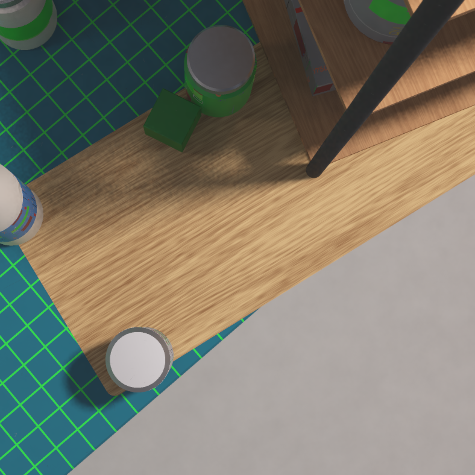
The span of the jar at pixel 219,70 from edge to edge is 6.2 cm.
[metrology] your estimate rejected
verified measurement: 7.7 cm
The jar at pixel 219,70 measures 7.7 cm across.
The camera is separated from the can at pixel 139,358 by 101.3 cm.
